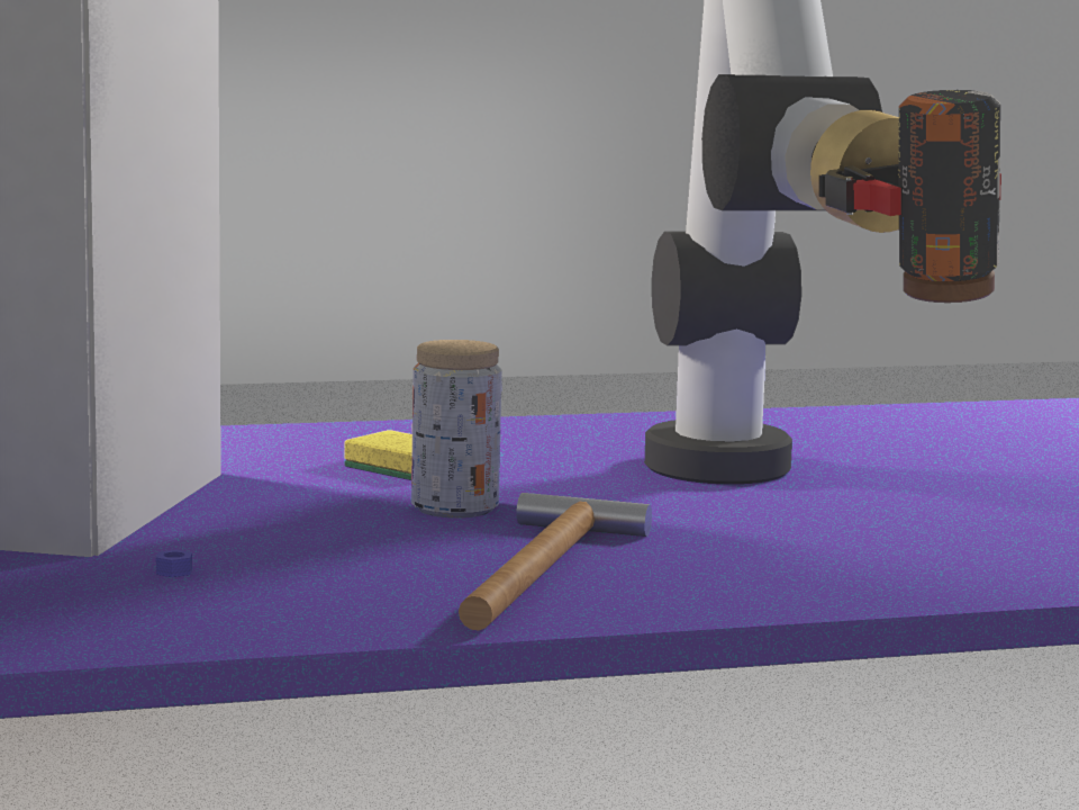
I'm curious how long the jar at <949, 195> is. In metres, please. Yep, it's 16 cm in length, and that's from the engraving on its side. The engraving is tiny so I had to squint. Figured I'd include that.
That's given as 0.16 metres.
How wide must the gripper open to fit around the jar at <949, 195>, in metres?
0.07 metres wide.
